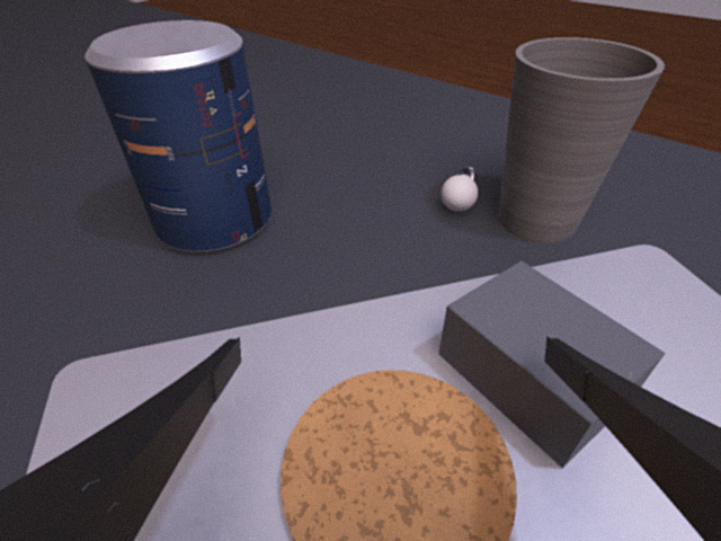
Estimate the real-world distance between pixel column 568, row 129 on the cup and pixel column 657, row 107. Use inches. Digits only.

95.3

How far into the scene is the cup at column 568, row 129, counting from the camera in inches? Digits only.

8.5

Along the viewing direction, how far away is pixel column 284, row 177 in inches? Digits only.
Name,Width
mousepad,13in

13.1

